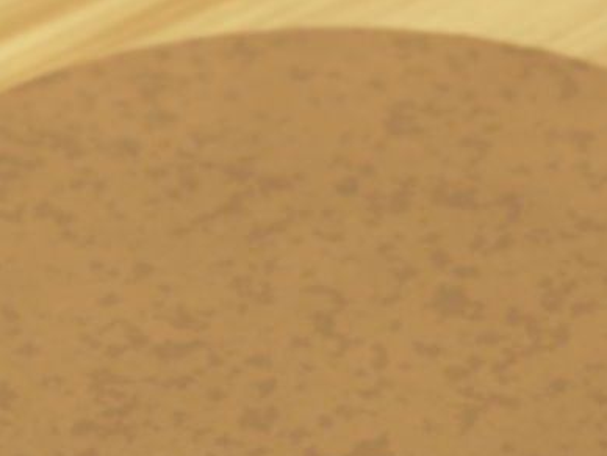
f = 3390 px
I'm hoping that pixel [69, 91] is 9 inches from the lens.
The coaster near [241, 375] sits 11 inches from the camera.
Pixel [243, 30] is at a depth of 13 inches.
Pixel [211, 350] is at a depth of 11 inches.
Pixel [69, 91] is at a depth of 13 inches.
